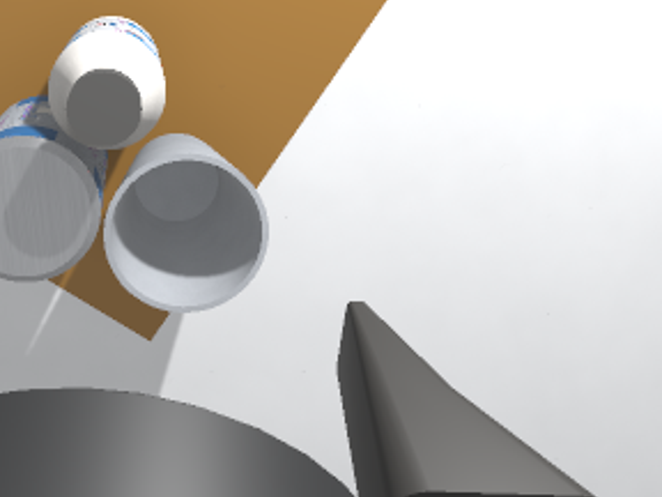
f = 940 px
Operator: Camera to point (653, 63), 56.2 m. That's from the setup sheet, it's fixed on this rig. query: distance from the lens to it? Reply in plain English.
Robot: I think there's been a mix-up: it looks like 56.2 cm, not 56.2 m.
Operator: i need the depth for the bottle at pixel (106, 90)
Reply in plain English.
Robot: Somewhere near 35.8 cm.
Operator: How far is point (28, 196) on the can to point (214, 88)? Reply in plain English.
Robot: ~15.5 cm
